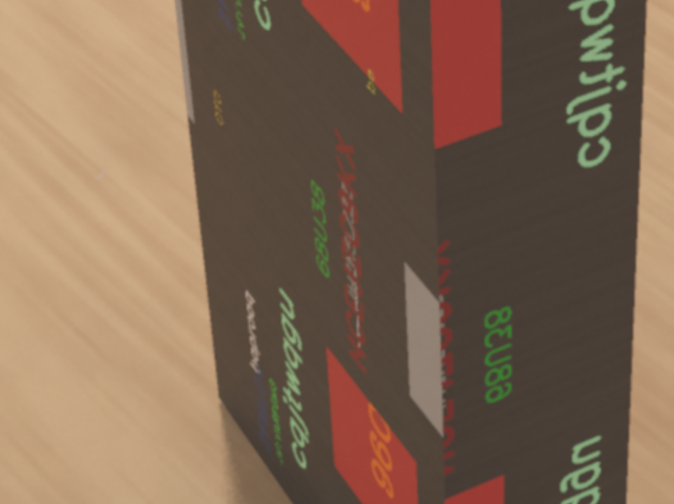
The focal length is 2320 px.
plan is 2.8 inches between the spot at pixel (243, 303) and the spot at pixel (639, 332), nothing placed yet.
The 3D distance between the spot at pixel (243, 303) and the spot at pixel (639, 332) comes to 3.7 inches.
